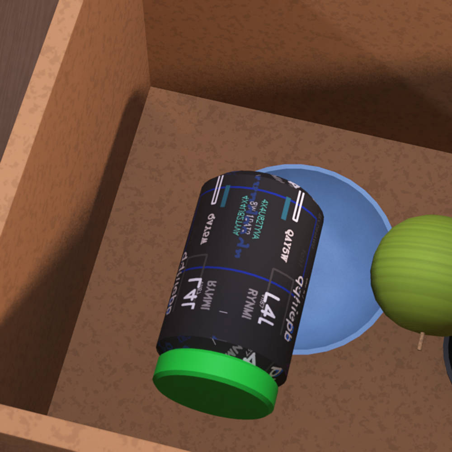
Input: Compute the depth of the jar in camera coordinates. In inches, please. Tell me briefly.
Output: Maybe 25 inches.
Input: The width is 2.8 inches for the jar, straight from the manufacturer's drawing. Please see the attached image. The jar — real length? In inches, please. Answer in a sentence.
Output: It's 5.4 inches long.
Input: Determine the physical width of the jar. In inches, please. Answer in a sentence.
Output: The answer is 2.8 inches.
